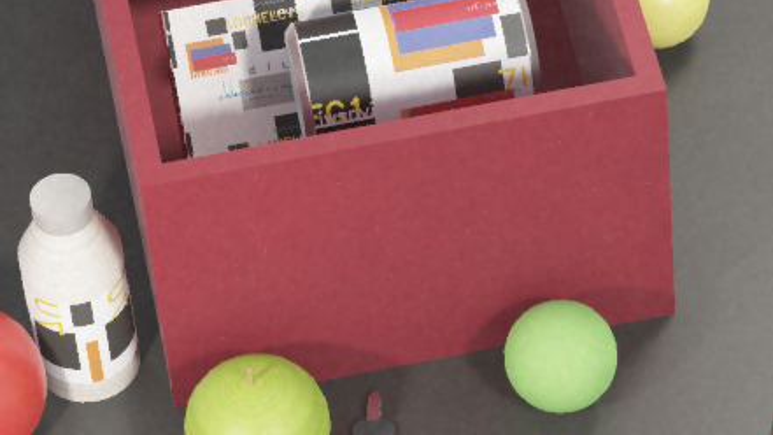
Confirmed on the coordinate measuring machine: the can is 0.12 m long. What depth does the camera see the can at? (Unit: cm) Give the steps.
True span ~ 12.0 cm (from the question)
Edges: (291, 81), (534, 36)
Span in pixels = sqrt((534 - 291)**2 + (81 - 36)**2) = 247 px
Focal length ~ 4810 px
Distance = focal length * true span / span in pixels = 4810 * 12.0 / 247 = 233.7 cm
